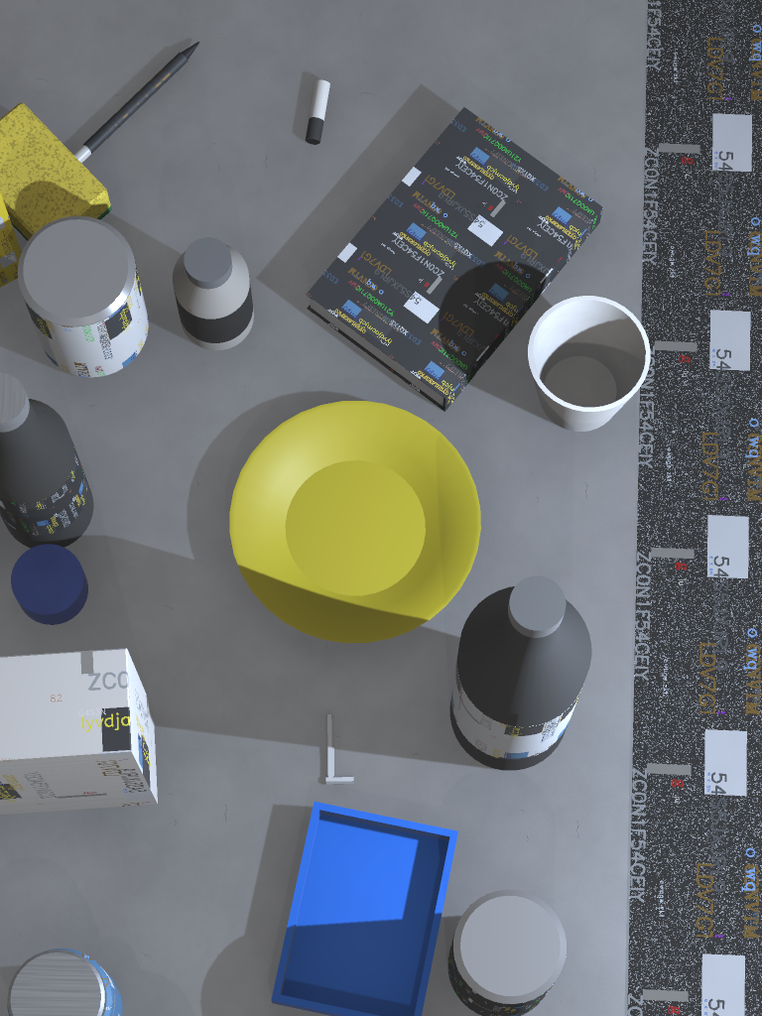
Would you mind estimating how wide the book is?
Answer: I'd say 0.12 metres.
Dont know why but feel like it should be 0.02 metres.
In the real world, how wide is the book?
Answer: 0.12 metres
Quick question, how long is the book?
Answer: Approximately 0.17 metres.
